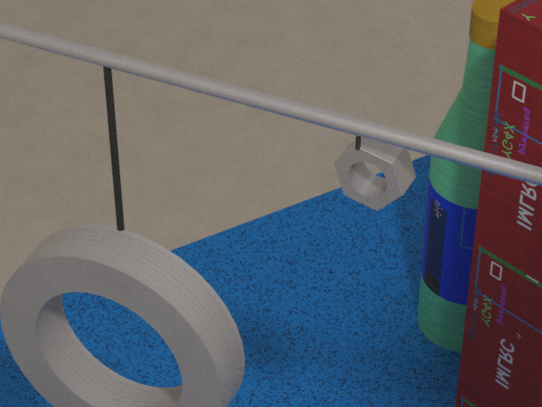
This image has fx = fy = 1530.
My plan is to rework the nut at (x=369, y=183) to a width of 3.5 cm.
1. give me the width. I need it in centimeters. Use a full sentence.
Width-wise, the nut at (x=369, y=183) comes in at 2.9 cm.
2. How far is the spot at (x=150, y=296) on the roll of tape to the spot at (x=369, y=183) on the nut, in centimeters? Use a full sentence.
The 3D distance between the spot at (x=150, y=296) on the roll of tape and the spot at (x=369, y=183) on the nut comes to 11.3 cm.
